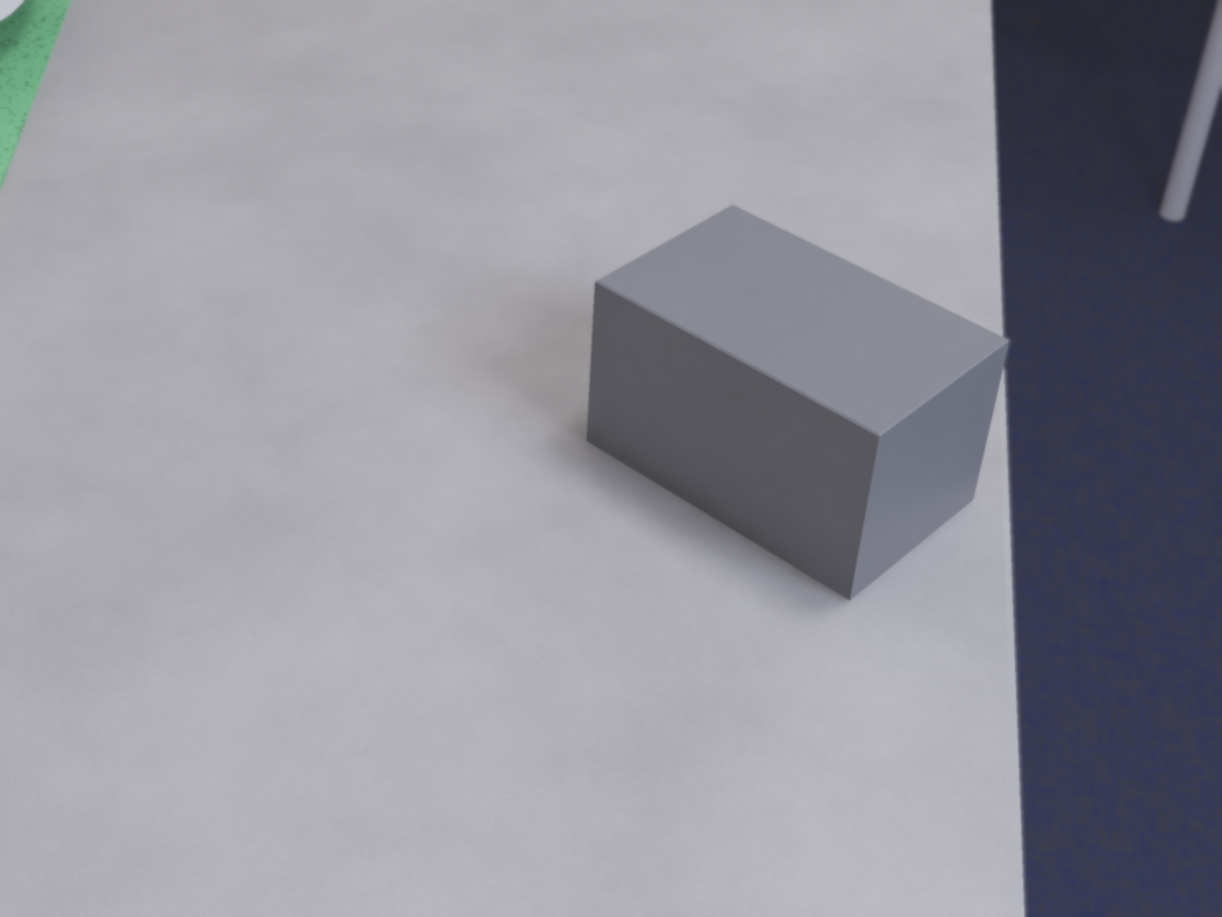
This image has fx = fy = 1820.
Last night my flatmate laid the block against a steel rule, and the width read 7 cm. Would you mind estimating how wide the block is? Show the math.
Actual size ≈ 7.0 cm (given)
There's nothing to calculate: the width is 7.0 cm.
